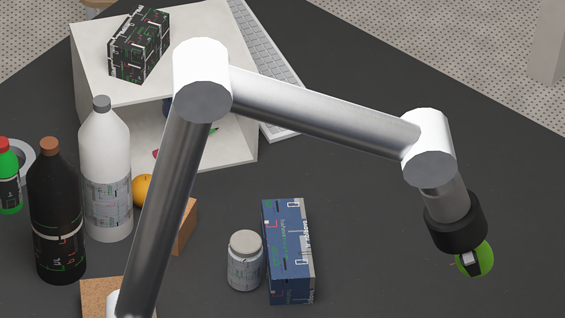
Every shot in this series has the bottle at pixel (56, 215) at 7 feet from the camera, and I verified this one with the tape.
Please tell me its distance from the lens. 7 feet
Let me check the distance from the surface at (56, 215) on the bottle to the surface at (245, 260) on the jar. 1 foot
